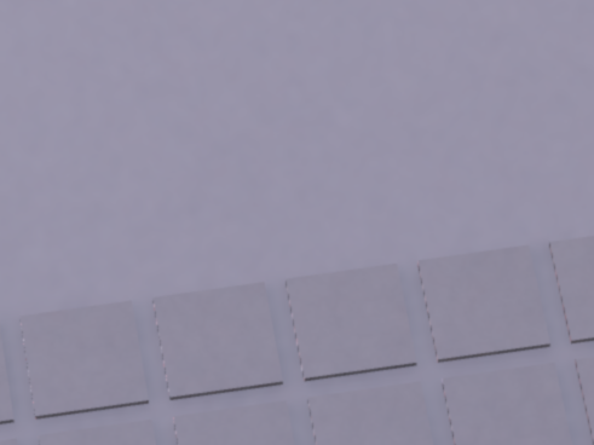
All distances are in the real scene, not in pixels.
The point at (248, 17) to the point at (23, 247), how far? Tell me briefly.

Estimated: 5 cm.

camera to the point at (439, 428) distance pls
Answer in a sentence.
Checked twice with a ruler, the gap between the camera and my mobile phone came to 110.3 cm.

The camera is 62.4 cm from the point at (439, 428).

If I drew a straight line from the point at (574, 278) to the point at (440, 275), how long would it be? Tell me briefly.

Around 1.9 cm.

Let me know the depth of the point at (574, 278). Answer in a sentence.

The point at (574, 278) sits about 63.4 cm away.

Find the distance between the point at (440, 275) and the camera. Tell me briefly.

Somewhere near 63.4 cm.

